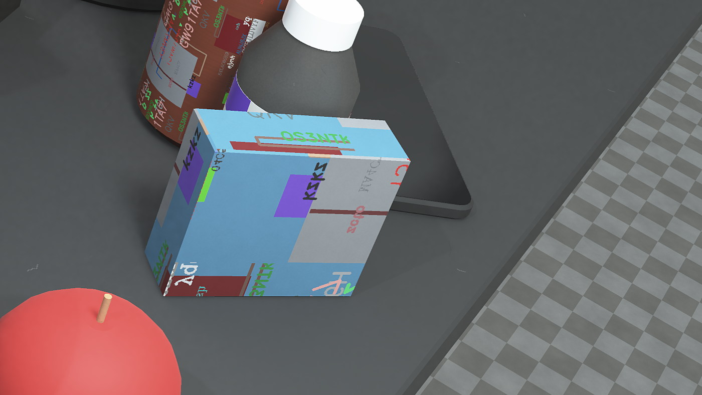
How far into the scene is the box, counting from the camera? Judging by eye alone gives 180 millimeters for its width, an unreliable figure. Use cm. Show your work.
True span ≈ 8.9 cm
Endpoints: (162, 201), (386, 215)
Span in the image = √((386 − 162)² + (215 − 201)²) = 224 px
Focal length ≈ 1570 px
Distance = focal length × true span / span in the image = 1570 × 8.9 / 224 = 62.4 cm
